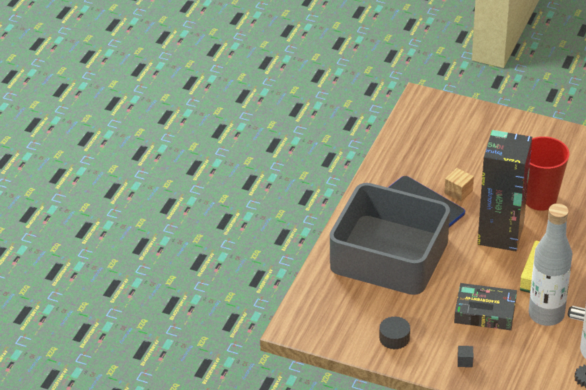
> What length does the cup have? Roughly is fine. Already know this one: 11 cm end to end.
11 cm
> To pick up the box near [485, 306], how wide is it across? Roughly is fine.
8 cm
